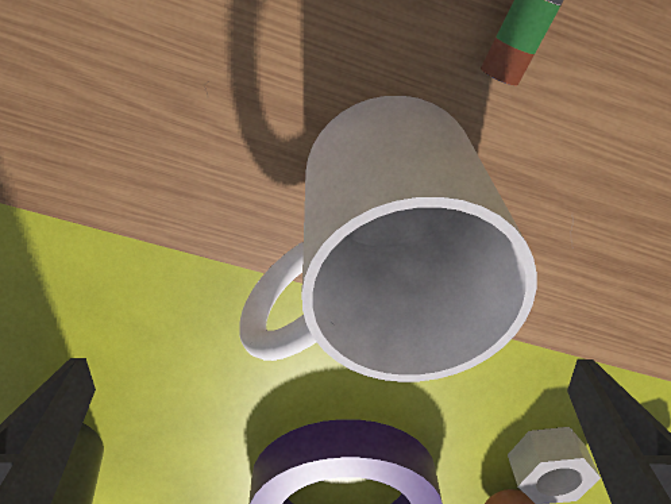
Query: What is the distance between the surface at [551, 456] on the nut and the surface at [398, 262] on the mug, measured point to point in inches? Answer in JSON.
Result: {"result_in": 6.1}
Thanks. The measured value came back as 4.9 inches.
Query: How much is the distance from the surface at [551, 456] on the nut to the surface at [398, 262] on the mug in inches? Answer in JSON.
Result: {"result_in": 4.9}
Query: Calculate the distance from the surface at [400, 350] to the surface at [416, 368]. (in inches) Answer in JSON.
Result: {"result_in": 0.3}
